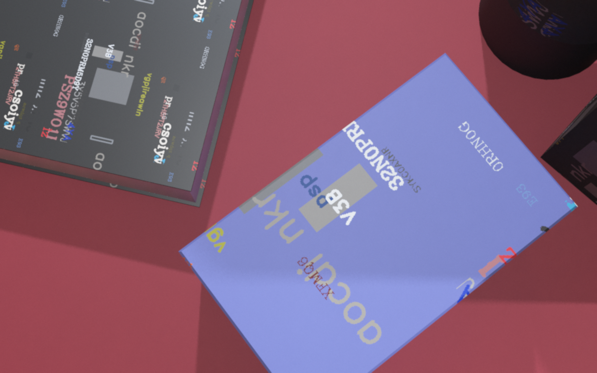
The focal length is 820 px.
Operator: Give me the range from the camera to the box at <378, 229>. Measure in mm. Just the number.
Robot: 274
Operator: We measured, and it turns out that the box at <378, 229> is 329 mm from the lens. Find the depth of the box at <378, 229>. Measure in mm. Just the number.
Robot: 329
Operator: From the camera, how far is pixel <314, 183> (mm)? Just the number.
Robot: 333
